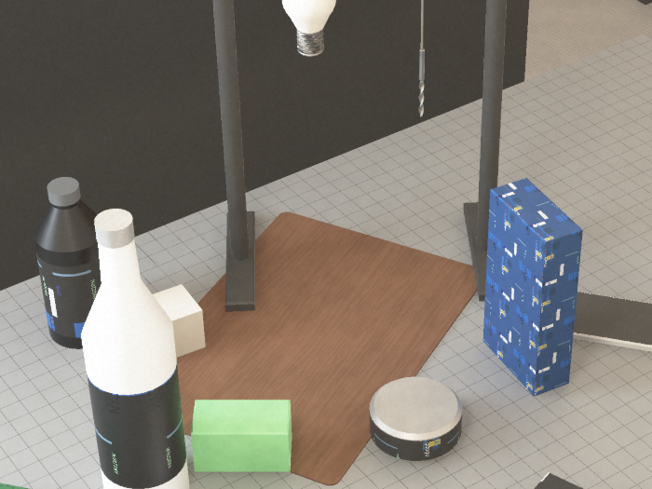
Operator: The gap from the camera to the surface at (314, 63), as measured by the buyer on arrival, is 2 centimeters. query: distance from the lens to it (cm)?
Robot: Roughly 214 centimeters. The 2 centimeters figure must have the wrong number or unit.
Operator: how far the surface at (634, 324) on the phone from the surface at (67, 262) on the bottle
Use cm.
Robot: Around 56 centimeters, point to point.
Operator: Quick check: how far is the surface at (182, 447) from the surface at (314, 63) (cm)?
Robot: approx 82 centimeters
